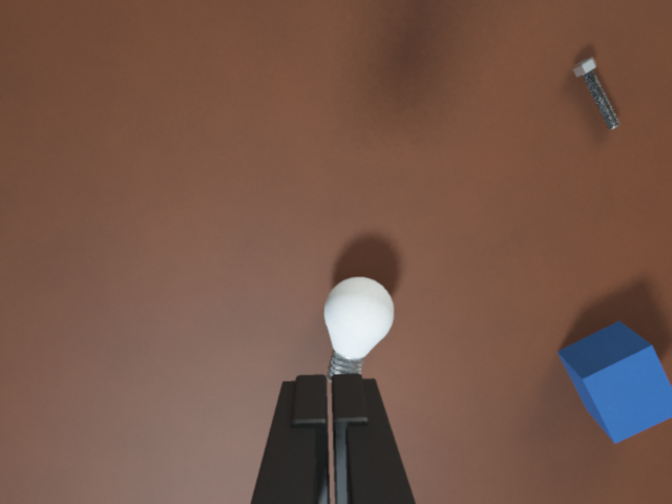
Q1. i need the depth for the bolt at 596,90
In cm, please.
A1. 18.5

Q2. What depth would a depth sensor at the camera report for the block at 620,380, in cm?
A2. 19

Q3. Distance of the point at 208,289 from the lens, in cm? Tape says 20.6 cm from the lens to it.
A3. 20.6

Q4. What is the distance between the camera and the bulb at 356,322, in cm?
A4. 18.3

